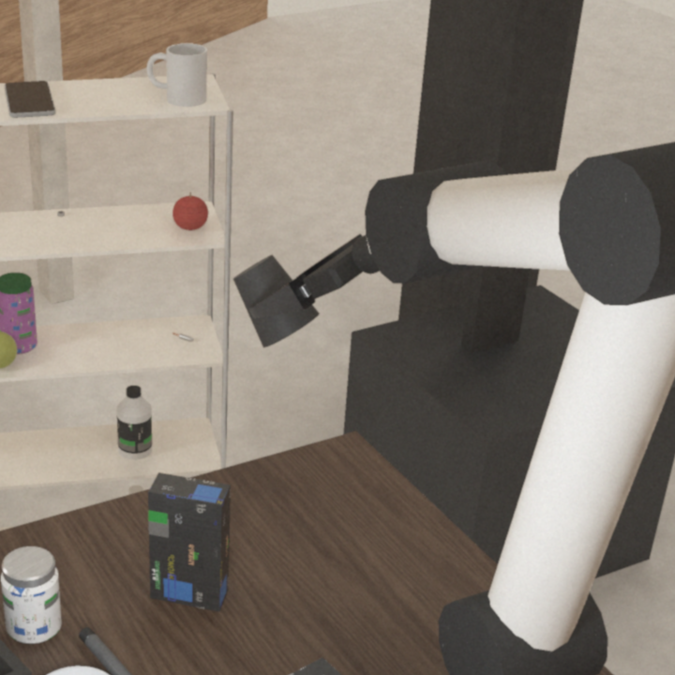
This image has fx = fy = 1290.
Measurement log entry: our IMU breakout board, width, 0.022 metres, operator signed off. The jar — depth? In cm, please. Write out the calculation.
True span ≈ 10.8 cm
Edge pixels: (27, 546), (34, 642)
Span in the image = √((34 - 27)² + (642 - 546)²) = 96 px
Distance = focal length · true span / span in the image = 1290 · 10.8 / 96 = 145.1 cm
